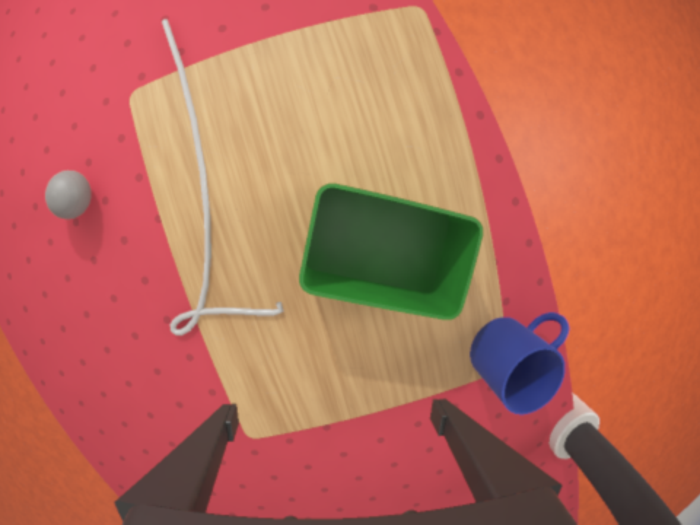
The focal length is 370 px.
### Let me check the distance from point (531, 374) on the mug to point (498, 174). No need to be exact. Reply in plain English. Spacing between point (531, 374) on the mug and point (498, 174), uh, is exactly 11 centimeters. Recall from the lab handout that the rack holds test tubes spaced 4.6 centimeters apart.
The answer is 11 centimeters.

